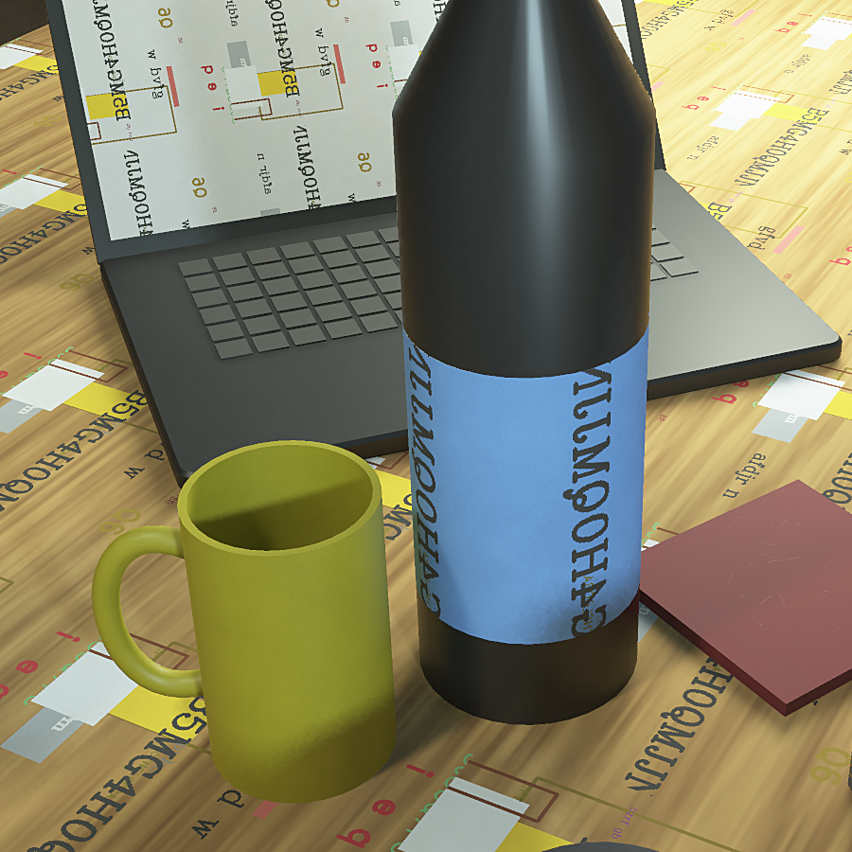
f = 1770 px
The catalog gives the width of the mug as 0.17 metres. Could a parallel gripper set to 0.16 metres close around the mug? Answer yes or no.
no
